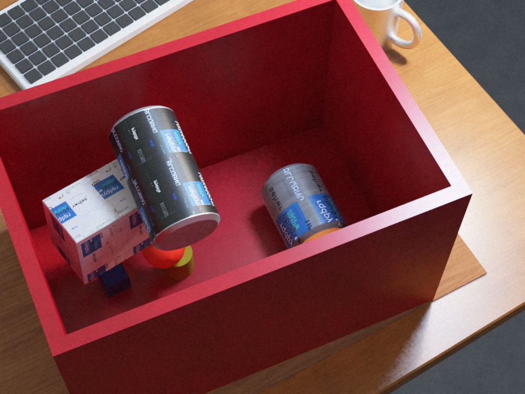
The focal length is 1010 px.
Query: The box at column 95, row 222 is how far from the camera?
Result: 93 centimetres
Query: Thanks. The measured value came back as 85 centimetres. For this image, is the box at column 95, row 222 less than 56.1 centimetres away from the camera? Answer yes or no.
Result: no
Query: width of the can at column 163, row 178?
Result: 5.9 centimetres
